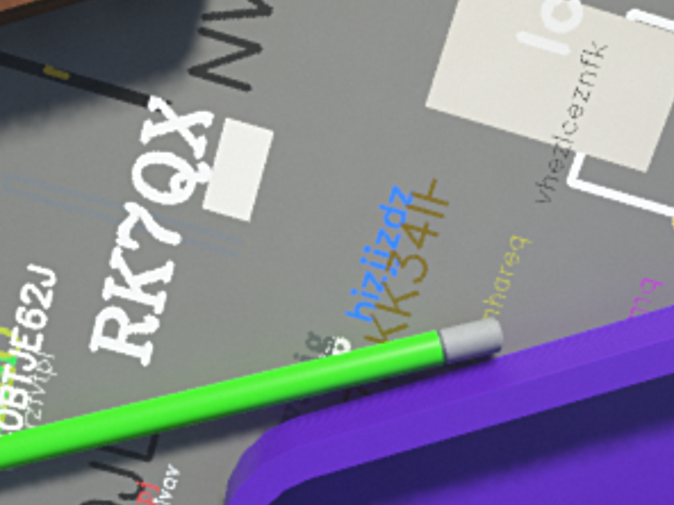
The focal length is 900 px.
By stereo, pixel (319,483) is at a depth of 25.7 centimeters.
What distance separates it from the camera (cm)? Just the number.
25.7
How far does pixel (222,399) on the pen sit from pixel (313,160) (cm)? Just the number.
7
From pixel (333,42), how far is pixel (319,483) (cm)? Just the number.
12.3
